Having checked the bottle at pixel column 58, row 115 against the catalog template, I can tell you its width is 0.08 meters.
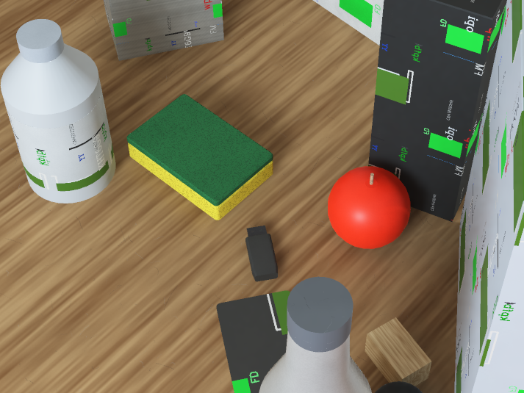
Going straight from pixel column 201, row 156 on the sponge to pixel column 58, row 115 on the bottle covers 0.147 meters.
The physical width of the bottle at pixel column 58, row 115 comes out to 0.08 meters.
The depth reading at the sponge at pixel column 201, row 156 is 0.973 meters.
